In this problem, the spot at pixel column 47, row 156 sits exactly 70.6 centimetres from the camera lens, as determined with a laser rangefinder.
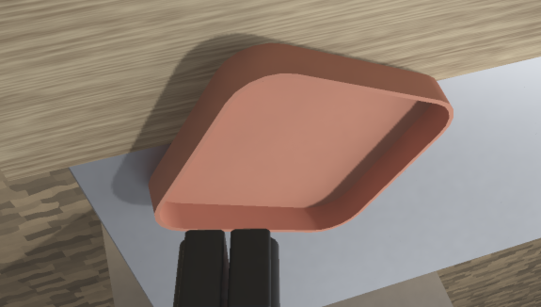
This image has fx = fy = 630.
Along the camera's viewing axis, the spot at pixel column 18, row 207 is 211.8 centimetres out.
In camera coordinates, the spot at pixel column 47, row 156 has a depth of 70.6 centimetres.
